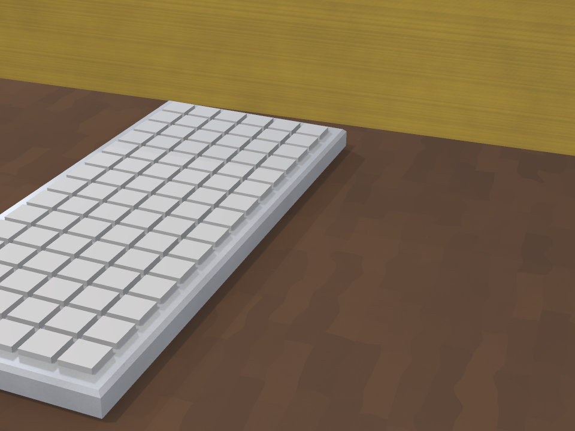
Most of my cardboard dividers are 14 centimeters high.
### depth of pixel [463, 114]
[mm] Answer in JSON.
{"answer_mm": 892}

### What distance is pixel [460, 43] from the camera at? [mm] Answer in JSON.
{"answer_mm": 865}

